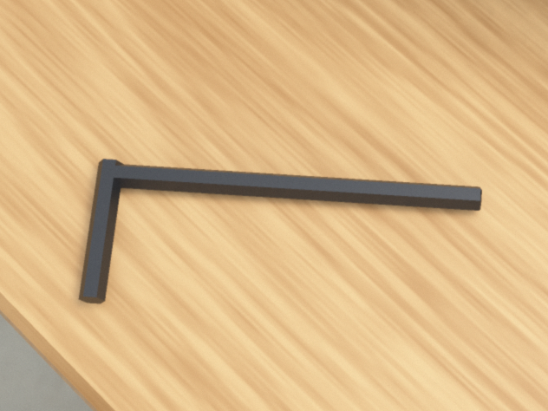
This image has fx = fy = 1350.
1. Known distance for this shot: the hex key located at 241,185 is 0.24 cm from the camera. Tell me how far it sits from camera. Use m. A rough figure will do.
Roughly 0.24m. The 0.24 cm figure must have the wrong number or unit.
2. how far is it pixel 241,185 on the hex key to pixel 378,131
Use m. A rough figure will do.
approx. 0.03m
